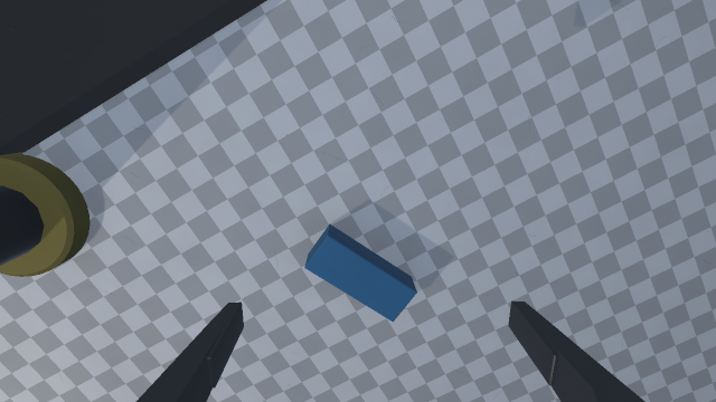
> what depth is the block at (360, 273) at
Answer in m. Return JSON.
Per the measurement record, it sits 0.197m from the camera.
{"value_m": 0.197}
